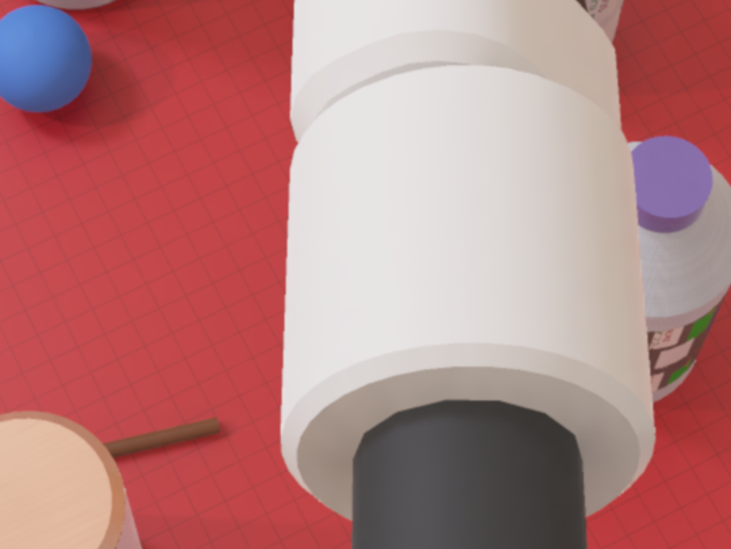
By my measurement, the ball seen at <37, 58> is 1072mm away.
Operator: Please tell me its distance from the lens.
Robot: Based on your figure, 1072mm.
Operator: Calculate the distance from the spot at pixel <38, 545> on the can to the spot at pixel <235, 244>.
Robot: Straight line: 256mm.
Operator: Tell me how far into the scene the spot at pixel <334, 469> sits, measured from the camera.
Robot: The camera is 529mm from the spot at pixel <334, 469>.
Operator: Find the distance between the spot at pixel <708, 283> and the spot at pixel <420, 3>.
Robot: I get 430mm.
